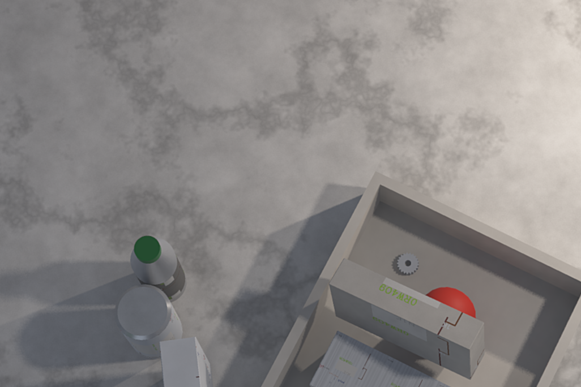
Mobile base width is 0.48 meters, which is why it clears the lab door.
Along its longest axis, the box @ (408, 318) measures 0.2 meters.
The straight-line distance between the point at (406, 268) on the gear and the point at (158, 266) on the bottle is 0.32 meters.
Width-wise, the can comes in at 0.06 meters.
